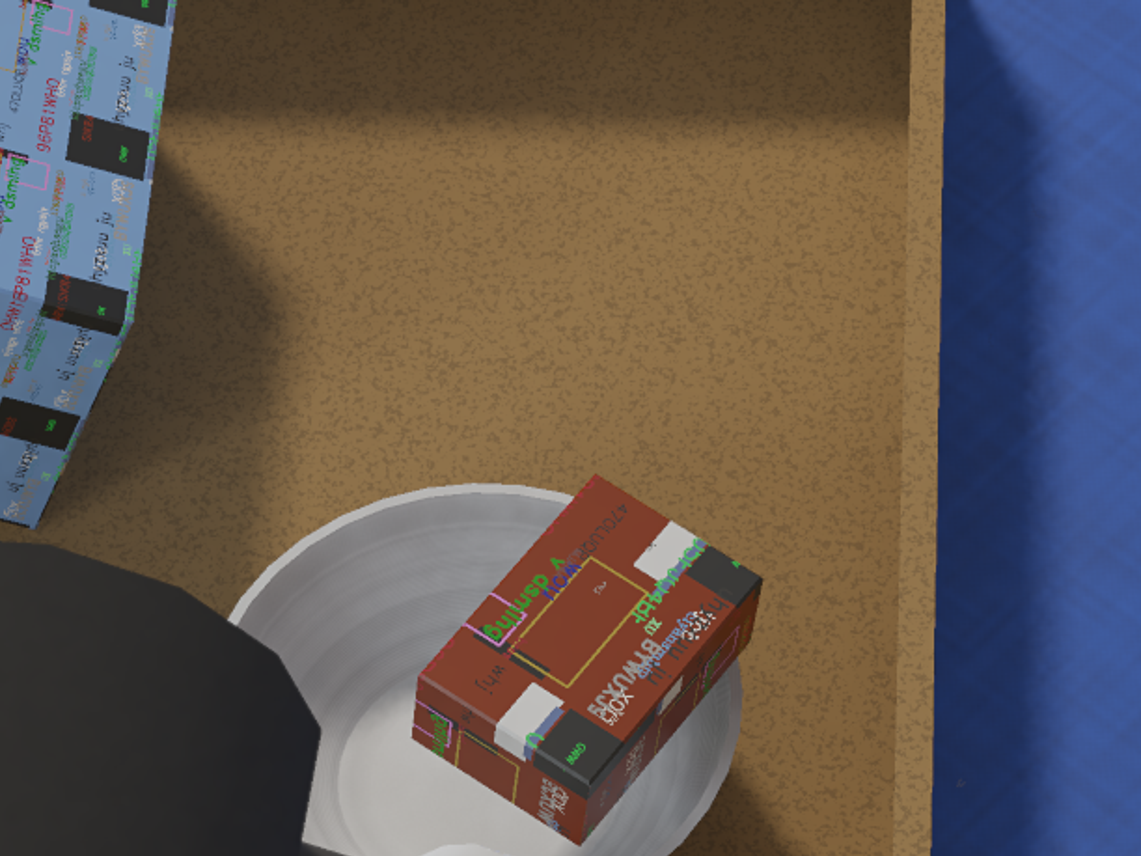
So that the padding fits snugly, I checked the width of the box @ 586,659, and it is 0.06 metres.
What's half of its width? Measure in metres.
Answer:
0.03
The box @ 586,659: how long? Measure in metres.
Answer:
0.09
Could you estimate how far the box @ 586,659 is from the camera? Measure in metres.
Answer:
1.27
